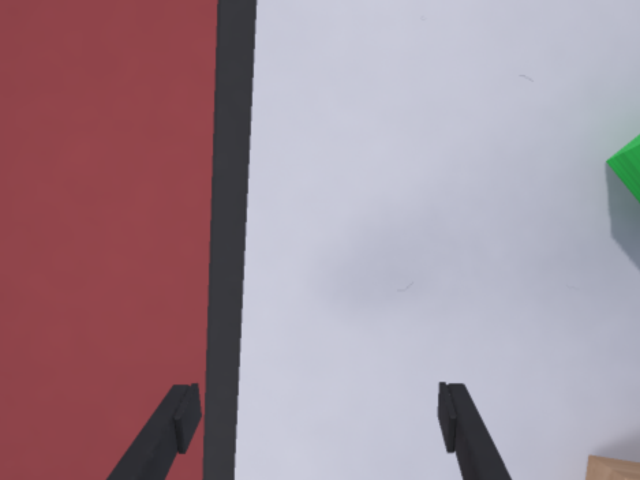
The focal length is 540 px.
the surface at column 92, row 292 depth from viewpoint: 1004 millimeters
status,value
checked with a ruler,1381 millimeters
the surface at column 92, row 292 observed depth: 1381 millimeters
